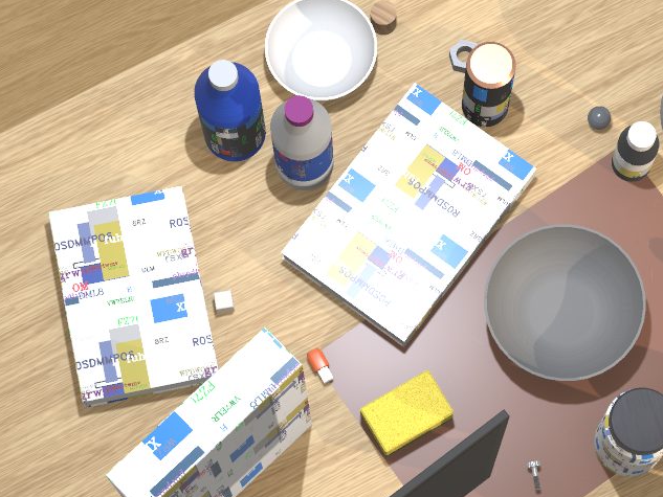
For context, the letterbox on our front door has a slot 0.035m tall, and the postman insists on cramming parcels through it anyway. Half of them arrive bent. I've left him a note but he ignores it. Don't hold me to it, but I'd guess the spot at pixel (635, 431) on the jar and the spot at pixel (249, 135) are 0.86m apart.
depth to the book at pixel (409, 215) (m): 2.28
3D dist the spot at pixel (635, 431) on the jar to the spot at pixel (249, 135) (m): 0.53
